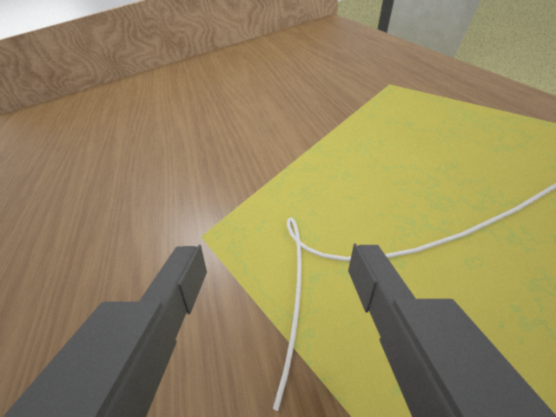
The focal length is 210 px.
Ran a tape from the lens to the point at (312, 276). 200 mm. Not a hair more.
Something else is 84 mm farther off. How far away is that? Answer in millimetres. 284 mm
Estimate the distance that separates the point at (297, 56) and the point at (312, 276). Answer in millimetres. 554 mm
